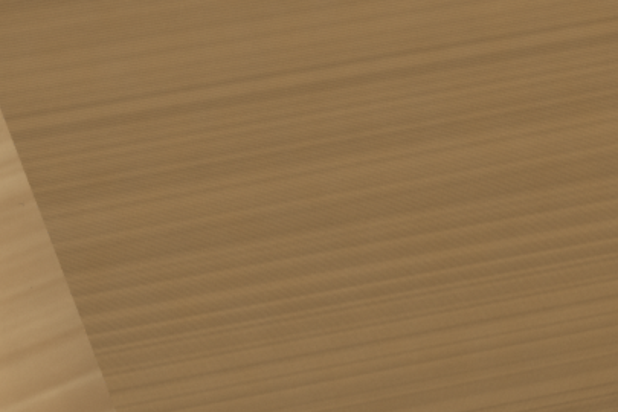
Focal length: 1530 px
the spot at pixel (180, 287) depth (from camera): 17 centimeters
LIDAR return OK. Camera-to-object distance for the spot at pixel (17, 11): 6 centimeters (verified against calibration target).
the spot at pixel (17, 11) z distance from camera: 6 centimeters
